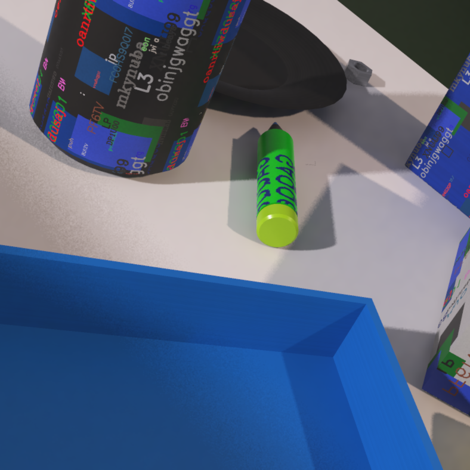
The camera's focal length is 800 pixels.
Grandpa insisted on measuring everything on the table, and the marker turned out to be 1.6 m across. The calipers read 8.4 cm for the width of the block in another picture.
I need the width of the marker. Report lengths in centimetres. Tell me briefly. I think there's been a mix-up: it looks like 1.6 cm, not 1.6 m.
